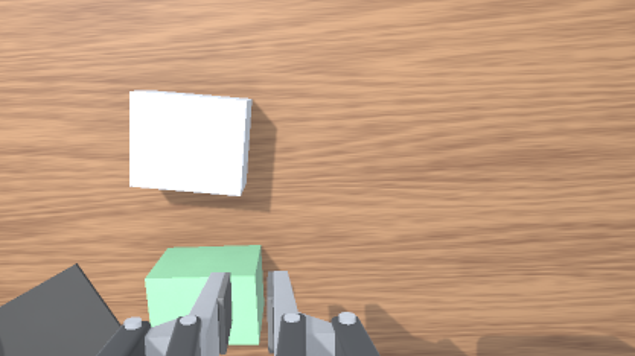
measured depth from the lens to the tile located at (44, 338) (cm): 28.7
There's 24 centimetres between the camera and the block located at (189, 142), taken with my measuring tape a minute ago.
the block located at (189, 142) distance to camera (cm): 24
